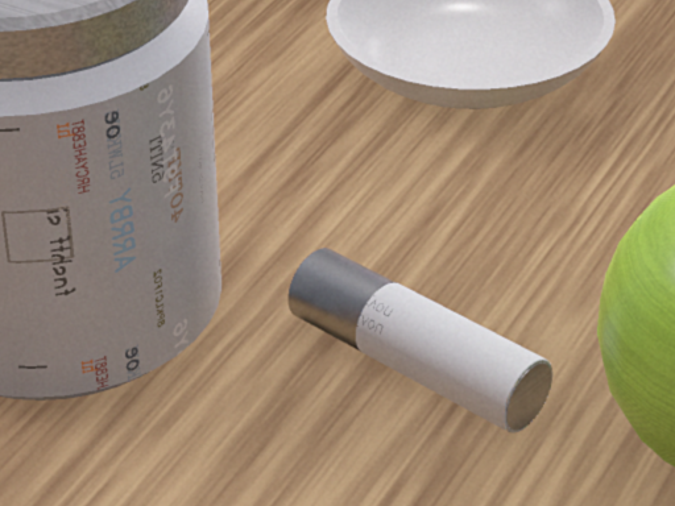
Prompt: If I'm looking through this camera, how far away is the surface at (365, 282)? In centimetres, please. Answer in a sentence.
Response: The scene depth at the surface at (365, 282) is 46.7 cm.

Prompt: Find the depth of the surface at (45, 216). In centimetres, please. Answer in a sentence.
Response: Measured from the camera, the surface at (45, 216) is 42.4 cm away.

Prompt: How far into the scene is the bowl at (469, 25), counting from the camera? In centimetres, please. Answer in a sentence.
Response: Along the camera's viewing axis, the bowl at (469, 25) is 59.3 cm out.

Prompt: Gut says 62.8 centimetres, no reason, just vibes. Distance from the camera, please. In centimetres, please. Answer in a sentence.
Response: The camera is separated from the bowl at (469, 25) by 59.3 cm.

